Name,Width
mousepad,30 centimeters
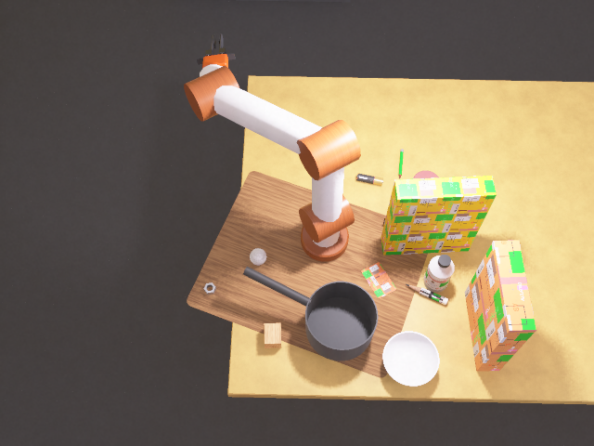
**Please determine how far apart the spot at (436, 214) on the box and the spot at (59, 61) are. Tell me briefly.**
They're about 200 centimeters apart.

